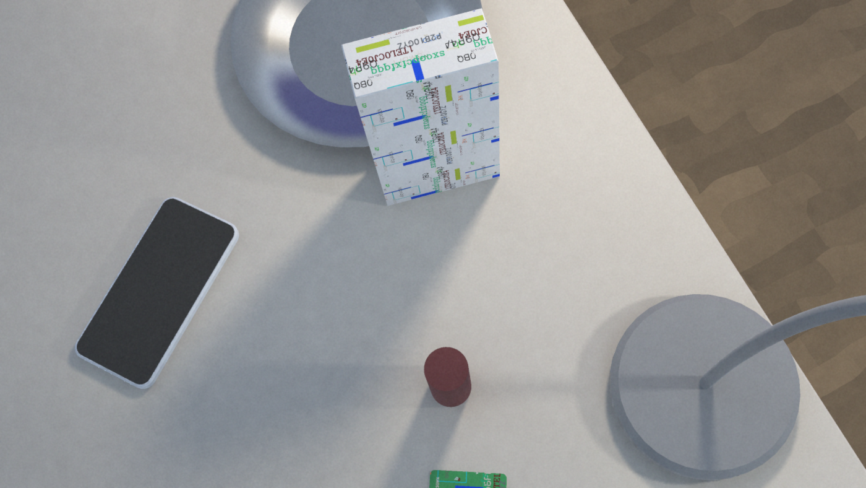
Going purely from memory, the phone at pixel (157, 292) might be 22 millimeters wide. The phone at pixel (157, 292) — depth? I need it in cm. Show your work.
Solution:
True span ≈ 6.9 cm
Edge pixels: (120, 269), (194, 313)
Span in pixels = √((194 − 120)² + (313 − 269)²) = 86 px
Focal length ≈ 1000 px
Depth = focal length × true span / span in pixels = 1000 × 6.9 / 86 = 80.2 cm
